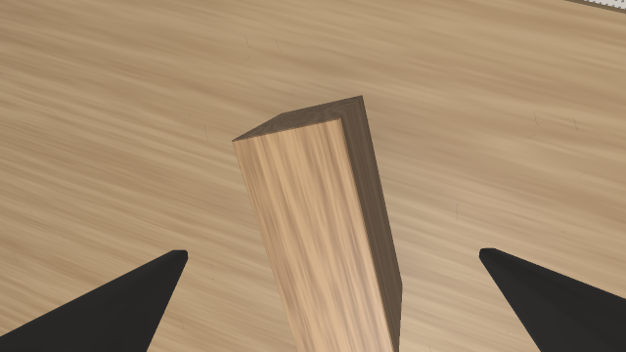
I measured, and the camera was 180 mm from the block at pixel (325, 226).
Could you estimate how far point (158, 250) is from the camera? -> Around 307 mm.
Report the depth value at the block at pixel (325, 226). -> 180 mm.
